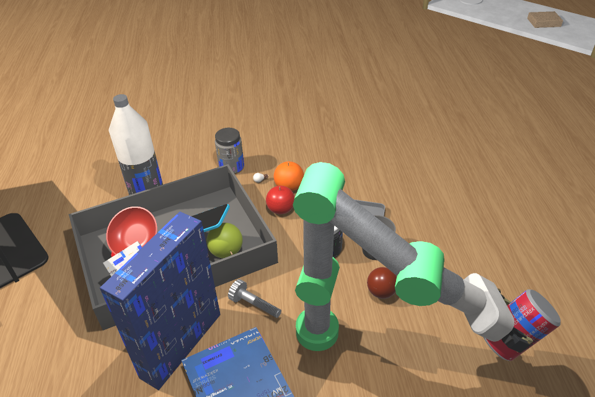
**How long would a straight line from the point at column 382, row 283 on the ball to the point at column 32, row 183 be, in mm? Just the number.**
983

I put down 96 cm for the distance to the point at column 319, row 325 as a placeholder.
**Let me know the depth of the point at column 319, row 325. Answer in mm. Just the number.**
1043

